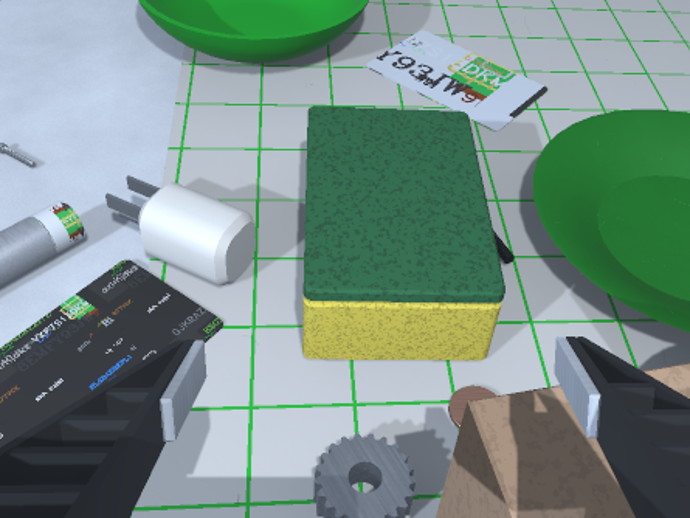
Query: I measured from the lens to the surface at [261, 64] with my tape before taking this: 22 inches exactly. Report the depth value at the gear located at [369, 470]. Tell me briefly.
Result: Depth: 13 inches.
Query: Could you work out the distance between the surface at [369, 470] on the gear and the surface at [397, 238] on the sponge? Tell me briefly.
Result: Straight line: 4.2 inches.
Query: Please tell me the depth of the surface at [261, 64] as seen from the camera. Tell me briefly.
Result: It's 22 inches.
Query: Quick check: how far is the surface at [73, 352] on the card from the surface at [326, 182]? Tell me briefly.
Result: It comes to 5.7 inches.
